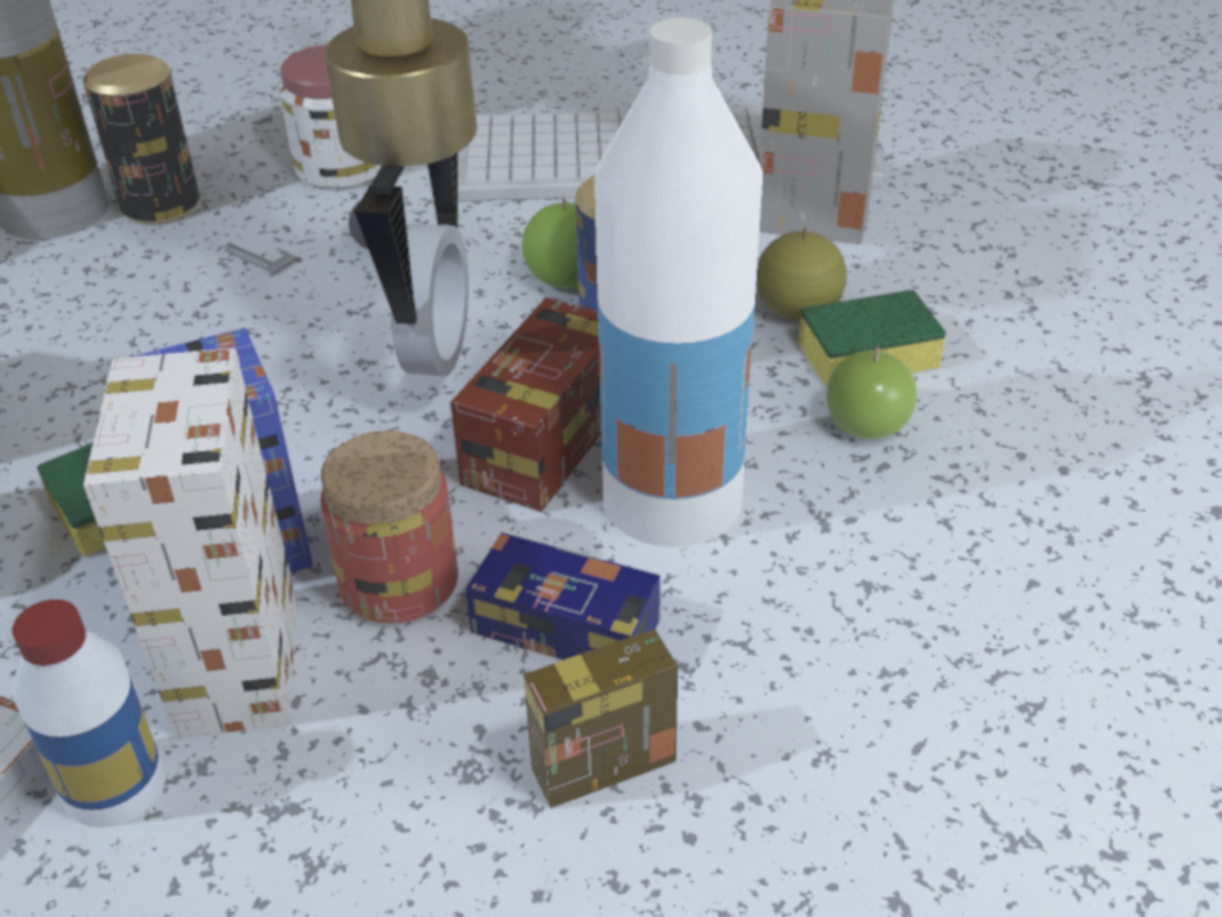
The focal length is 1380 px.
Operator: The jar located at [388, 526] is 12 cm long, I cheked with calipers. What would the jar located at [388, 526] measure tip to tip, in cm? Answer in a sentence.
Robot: It's 12 cm long.
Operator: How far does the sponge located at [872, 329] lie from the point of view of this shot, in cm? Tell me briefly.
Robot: 104.2 cm from the camera.
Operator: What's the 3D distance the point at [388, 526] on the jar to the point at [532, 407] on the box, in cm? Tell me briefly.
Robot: 14.5 cm
